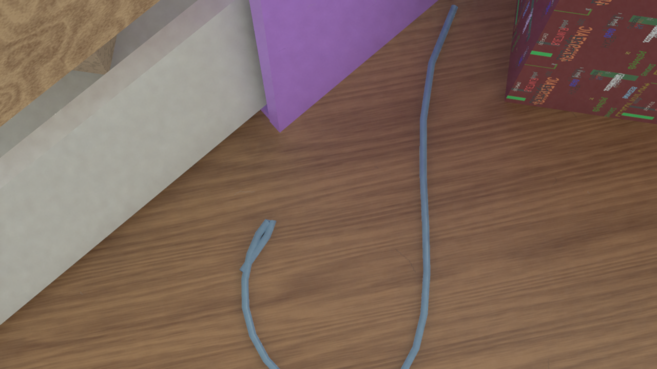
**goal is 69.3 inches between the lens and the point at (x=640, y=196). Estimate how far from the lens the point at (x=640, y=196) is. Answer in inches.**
18.6 inches

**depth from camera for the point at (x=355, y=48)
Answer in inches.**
18 inches

